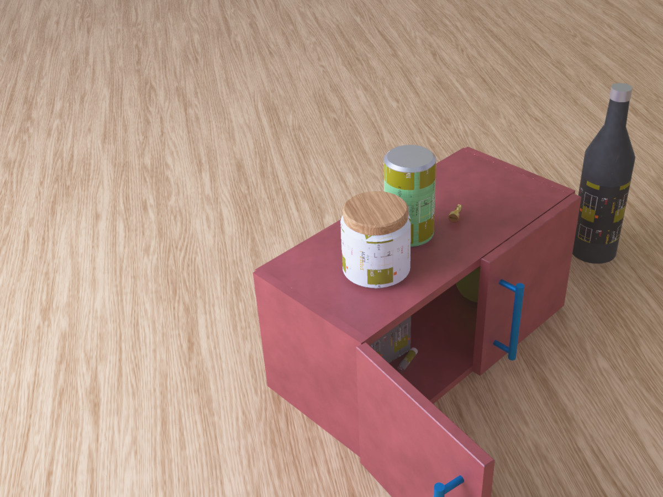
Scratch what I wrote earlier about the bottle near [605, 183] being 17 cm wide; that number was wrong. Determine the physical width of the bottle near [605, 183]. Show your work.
Depth ≈ 129.0 cm
Opposite edges: (582, 168), (631, 177)
Size in pixels = √((631 - 582)² + (177 - 168)²) = 50 px
Focal length ≈ 820 px
Physical size = depth × size in pixels / focal length = 129.0 × 50 / 820 = 7.9 cm
